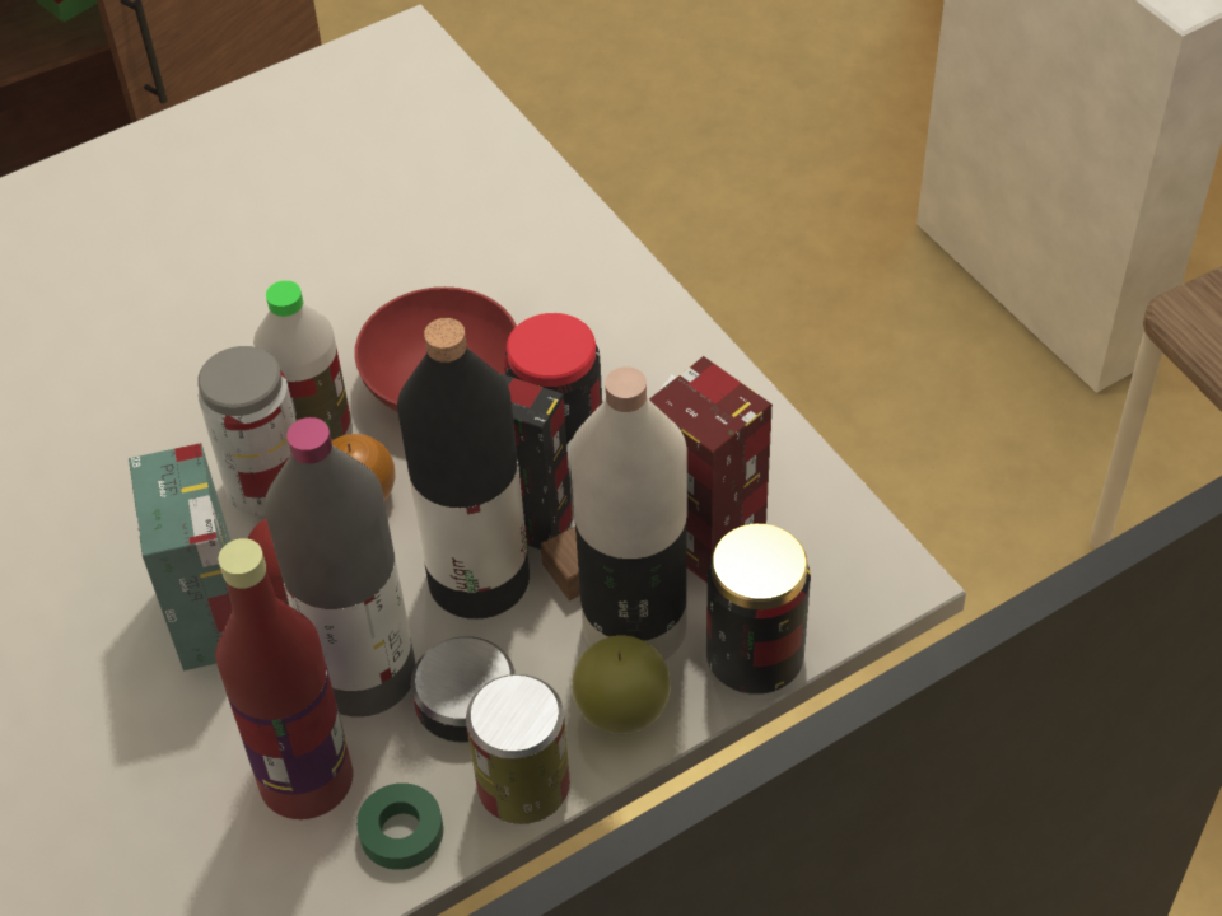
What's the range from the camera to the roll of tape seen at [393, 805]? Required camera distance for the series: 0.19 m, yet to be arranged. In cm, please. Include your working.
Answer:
Actual size ~ 6.4 cm
Edges: (359, 834), (440, 818)
Size in pixels = sqrt((440 - 359)**2 + (834 - 818)**2) = 83 px
Focal length ~ 2000 px
Depth = focal length * actual size / size in pixels = 2000 * 6.4 / 83 = 154.2 cm
